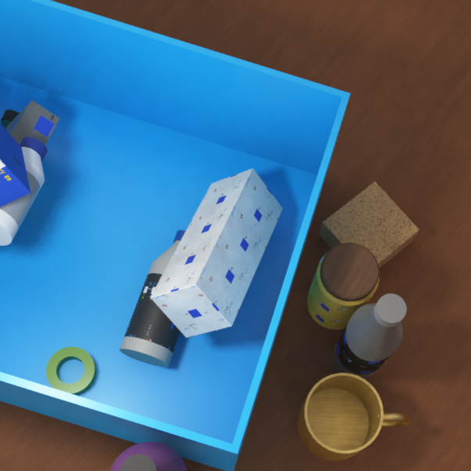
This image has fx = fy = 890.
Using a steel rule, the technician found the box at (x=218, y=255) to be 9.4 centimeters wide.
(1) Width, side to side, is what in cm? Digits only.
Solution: 9.4
